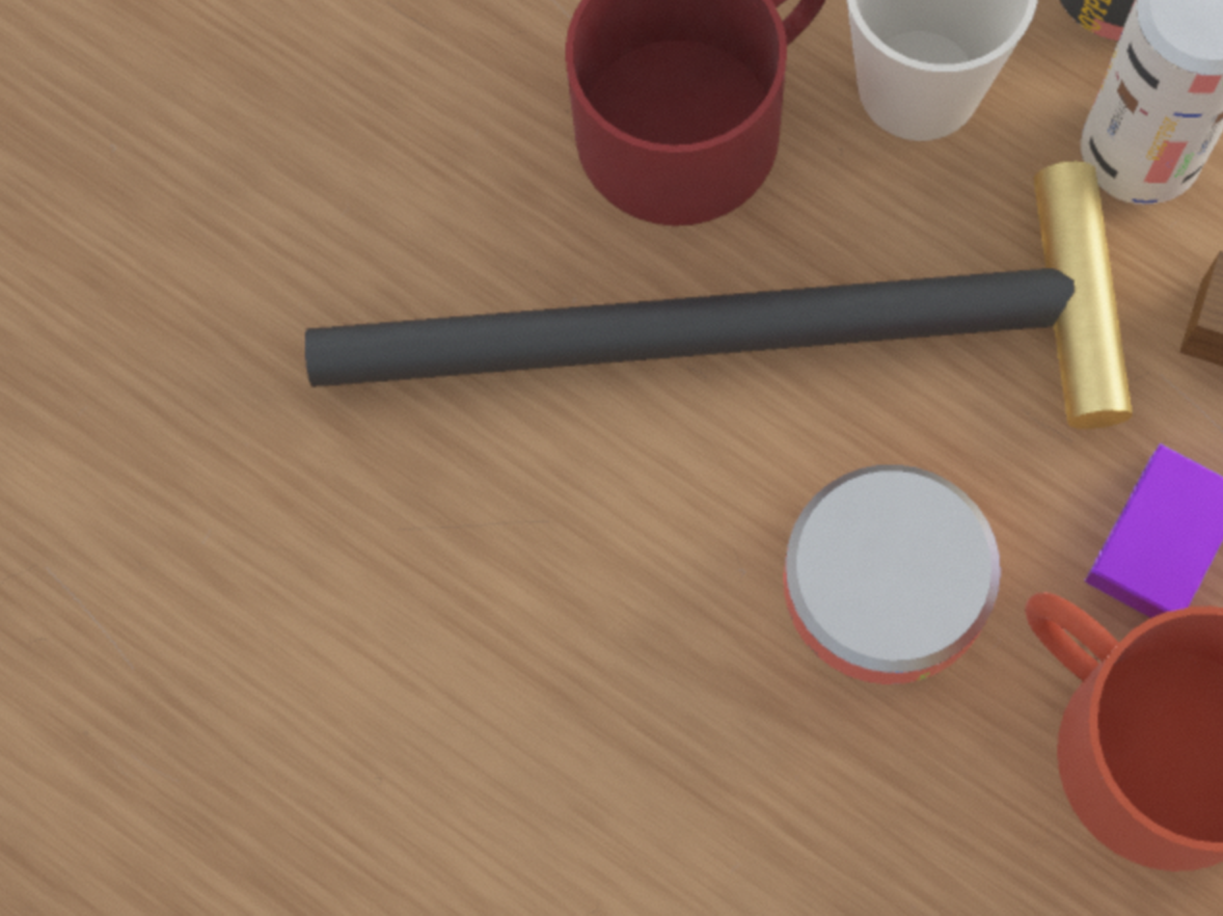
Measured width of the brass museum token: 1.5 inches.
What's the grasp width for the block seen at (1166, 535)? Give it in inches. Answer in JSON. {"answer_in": 1.6}
